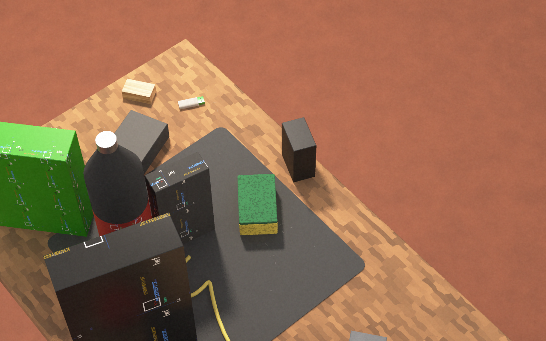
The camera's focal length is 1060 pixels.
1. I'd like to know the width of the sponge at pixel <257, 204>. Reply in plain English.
The width of the sponge at pixel <257, 204> is 0.06 meters.
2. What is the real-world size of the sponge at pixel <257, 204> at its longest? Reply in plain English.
Along its longest axis, the sponge at pixel <257, 204> measures 0.1 meters.
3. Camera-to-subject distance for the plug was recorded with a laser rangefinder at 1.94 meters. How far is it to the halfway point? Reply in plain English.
Going by the figure you gave, it's 0.97 meters.
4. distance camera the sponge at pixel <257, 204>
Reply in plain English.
The depth of the sponge at pixel <257, 204> is 1.77 meters.
